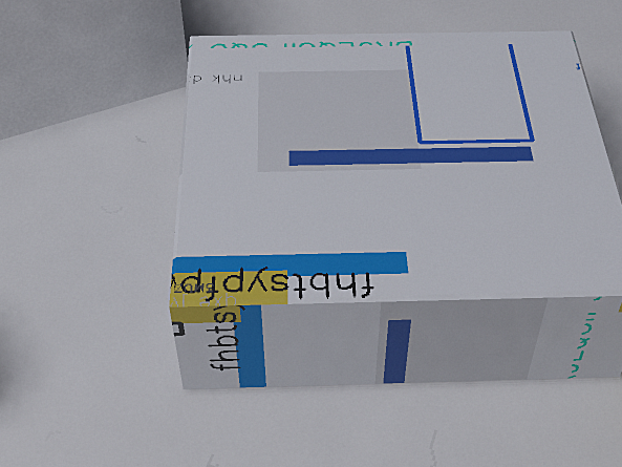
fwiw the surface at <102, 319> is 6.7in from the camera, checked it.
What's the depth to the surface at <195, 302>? Approx. 5.7in
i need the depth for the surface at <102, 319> 6.7in
